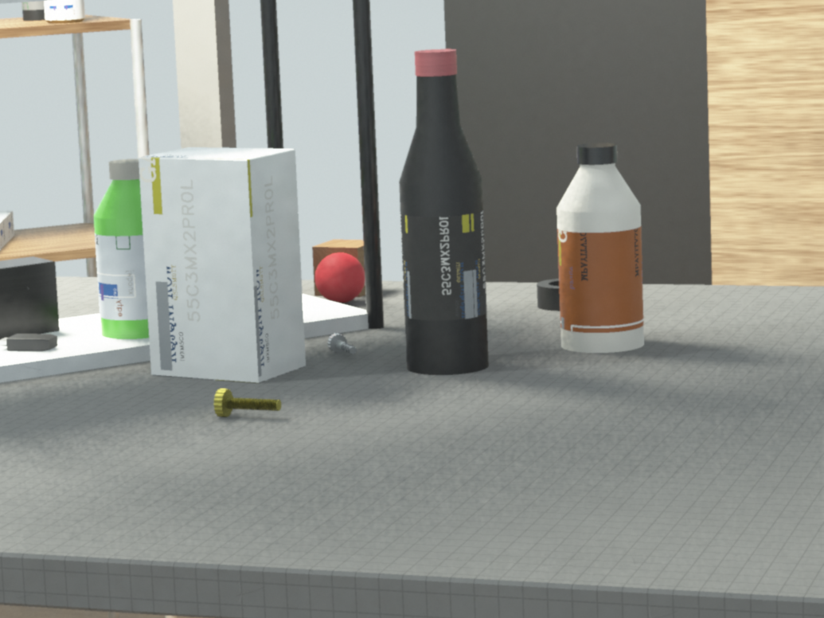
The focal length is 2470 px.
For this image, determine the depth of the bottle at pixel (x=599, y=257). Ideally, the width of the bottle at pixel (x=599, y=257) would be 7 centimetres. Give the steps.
Physical span ≈ 6.1 cm
Opposite edges: (558, 249), (641, 246)
Span in pixels = √((641 - 558)² + (249 - 246)²) = 83 px
Distance from the camera = focal length · physical span / span in pixels = 2470 · 6.1 / 83 = 181.5 cm
